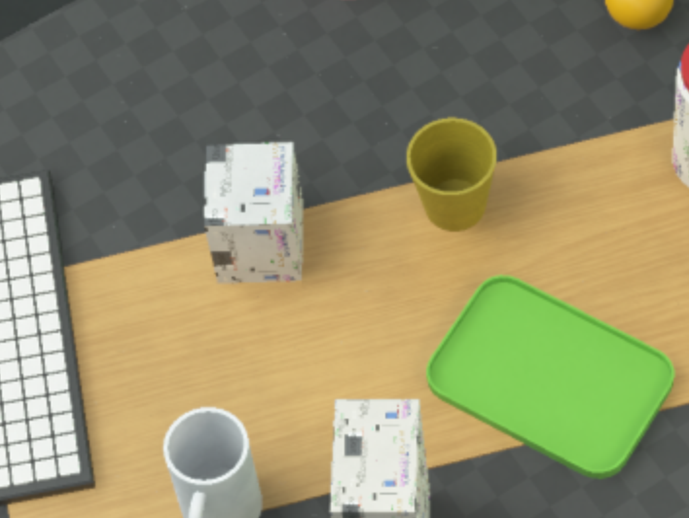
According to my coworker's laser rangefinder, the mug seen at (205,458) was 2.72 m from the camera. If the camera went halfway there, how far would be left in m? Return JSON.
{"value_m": 1.36}
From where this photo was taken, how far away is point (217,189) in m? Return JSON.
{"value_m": 2.77}
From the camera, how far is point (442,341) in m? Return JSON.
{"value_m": 2.79}
